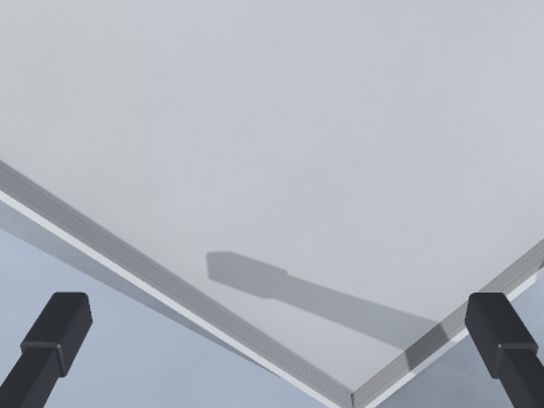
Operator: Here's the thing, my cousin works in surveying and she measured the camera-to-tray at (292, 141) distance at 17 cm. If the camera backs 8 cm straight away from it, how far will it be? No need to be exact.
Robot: 25 cm.
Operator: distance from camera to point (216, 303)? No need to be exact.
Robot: 20 cm.
